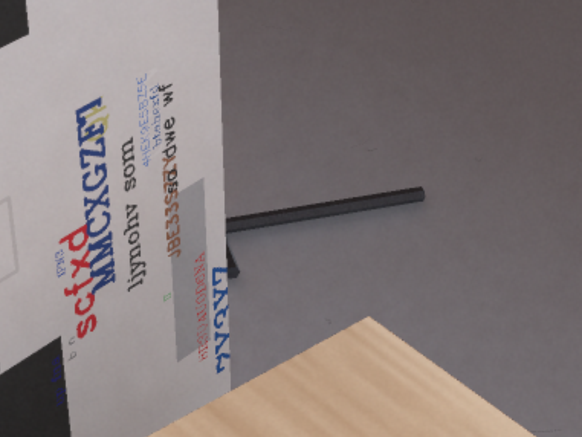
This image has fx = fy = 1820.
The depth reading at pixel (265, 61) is 461 millimetres.
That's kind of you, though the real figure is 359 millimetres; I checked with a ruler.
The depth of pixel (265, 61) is 359 millimetres.
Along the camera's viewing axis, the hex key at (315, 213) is 315 millimetres out.
